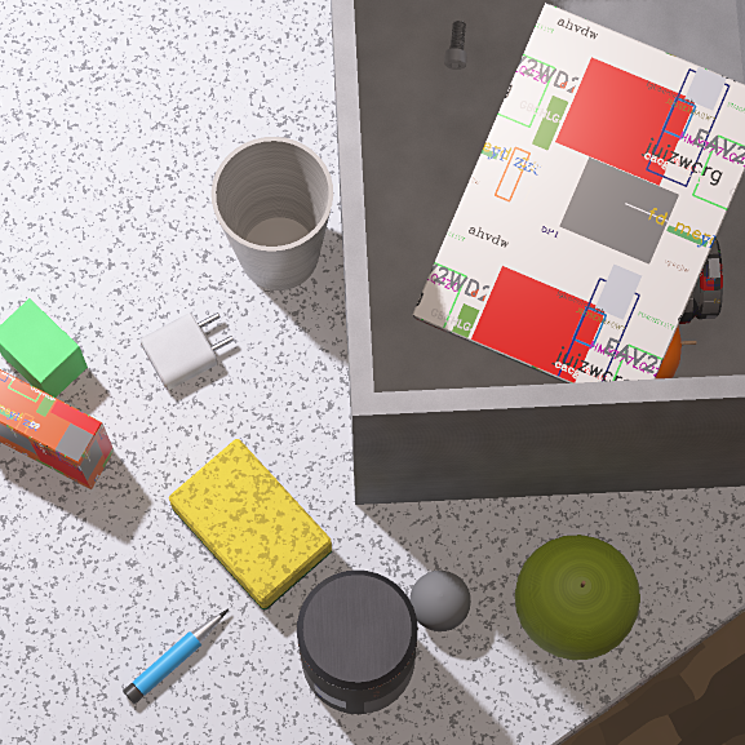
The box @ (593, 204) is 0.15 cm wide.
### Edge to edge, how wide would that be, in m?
I think there's been a mix-up: it looks like 0.15 metres, not 0.15 cm.

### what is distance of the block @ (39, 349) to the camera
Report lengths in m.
~1.52 metres

